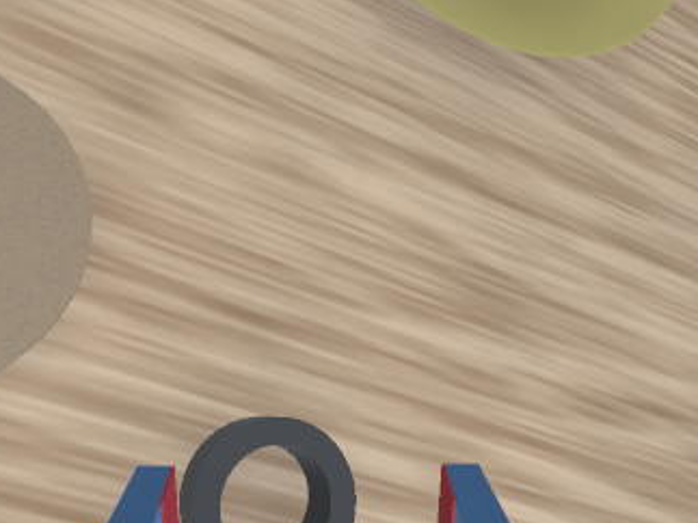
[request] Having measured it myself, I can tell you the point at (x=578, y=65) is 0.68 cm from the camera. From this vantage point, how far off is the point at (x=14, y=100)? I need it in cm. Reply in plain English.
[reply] Looks like 19.4 cm.
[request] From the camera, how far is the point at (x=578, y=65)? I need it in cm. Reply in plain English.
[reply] It looks closer to 29.3 cm, so I'd double-check that 0.68 cm.
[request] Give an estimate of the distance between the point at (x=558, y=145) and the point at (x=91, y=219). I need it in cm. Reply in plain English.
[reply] I'd say 18.3 cm.
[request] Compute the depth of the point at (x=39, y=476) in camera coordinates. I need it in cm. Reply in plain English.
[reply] Somewhere near 18.1 cm.
